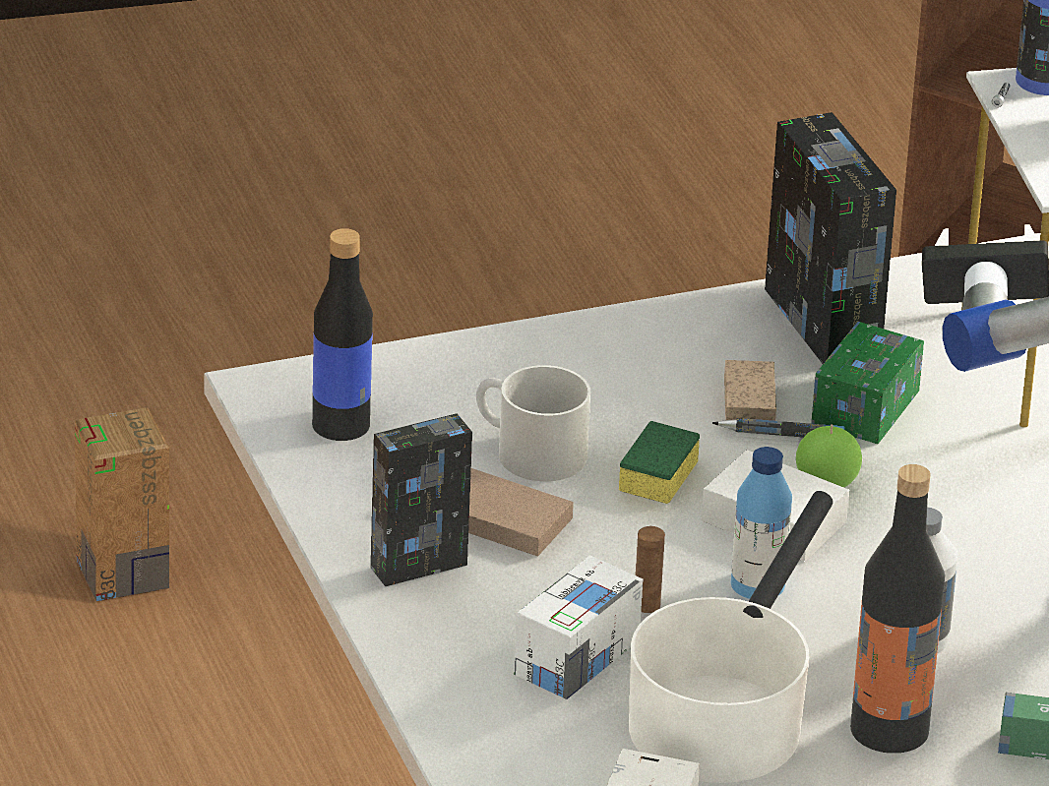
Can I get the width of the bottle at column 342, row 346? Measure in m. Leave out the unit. 0.06
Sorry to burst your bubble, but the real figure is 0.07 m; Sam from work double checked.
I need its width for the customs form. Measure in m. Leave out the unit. 0.07
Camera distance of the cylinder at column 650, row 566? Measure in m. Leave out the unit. 6.16
